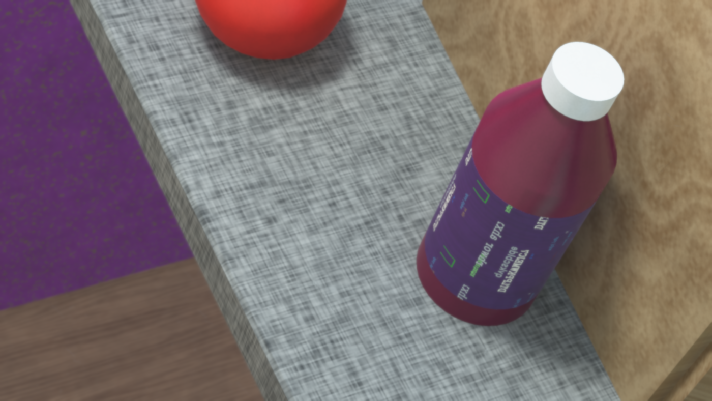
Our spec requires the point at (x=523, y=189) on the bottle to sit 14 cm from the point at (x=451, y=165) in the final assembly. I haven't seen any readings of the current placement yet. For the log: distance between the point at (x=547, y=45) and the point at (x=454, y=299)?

Looks like 12.5 cm.

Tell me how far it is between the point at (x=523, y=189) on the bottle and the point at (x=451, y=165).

They're about 13.4 cm apart.

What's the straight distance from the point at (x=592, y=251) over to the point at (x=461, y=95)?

I get 12.7 cm.

